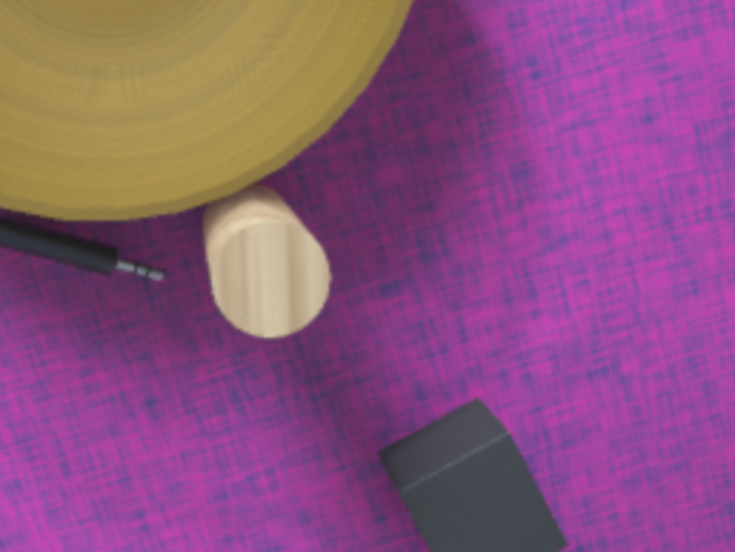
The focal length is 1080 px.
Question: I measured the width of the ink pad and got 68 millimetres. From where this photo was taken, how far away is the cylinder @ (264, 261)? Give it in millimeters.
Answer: 228 mm.

